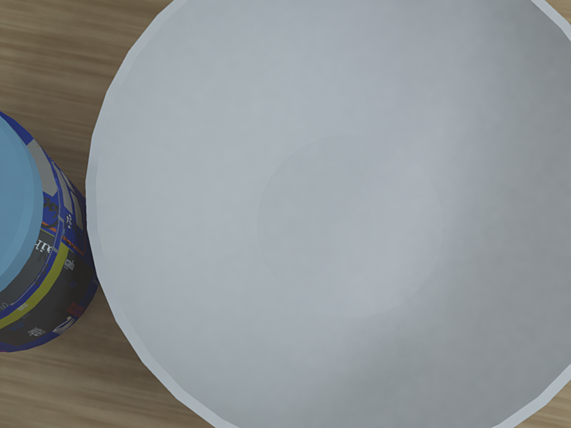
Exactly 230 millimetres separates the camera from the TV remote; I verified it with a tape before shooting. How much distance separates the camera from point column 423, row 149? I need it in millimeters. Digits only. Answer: 384
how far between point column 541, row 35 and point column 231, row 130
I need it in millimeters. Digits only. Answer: 107
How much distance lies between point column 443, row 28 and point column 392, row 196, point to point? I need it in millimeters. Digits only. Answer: 60
